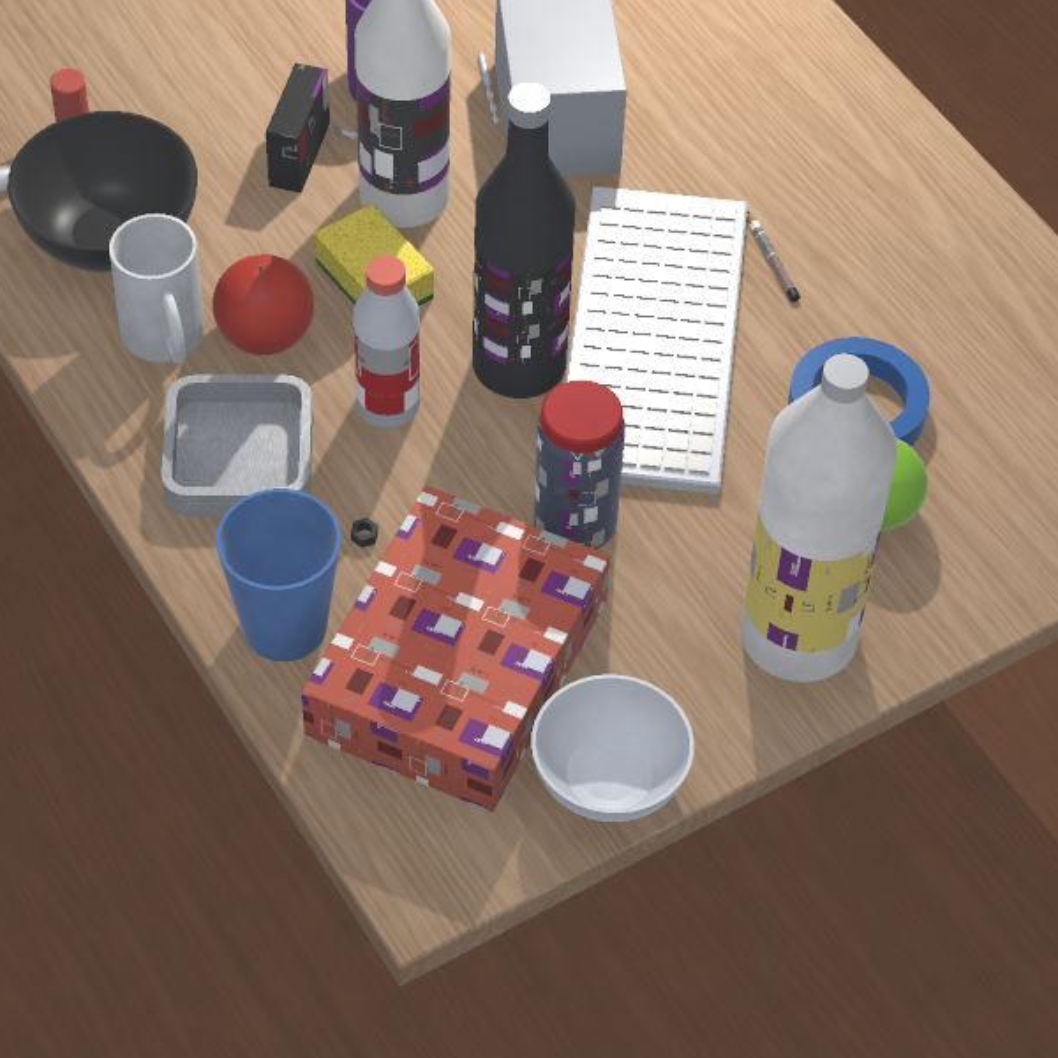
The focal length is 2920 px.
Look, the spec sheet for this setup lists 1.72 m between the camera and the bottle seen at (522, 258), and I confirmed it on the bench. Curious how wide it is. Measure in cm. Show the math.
Distance = 172.0 cm (from the question)
Opposite edges: (474, 239), (571, 241)
Apparent size = sqrt((571 - 474)^2 + (241 - 239)^2) = 97 px
Real size = distance * apparent size / focal length = 172.0 * 97 / 2920 = 5.7 cm
